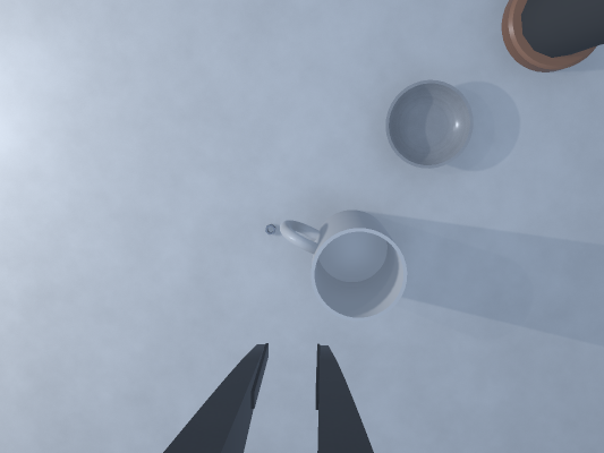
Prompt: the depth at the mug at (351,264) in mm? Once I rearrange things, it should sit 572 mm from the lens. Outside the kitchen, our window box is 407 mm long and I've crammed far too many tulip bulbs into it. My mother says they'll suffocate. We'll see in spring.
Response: Maybe 485 mm.

